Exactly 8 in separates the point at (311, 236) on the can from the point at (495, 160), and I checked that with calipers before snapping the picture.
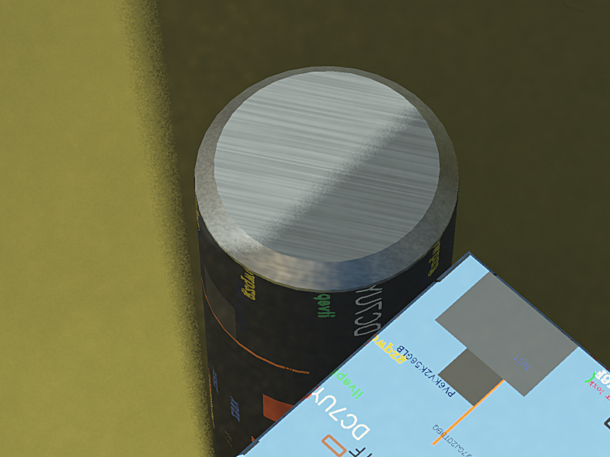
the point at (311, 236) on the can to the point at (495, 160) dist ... 8 in.
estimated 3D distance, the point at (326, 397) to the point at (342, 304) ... 3 in.
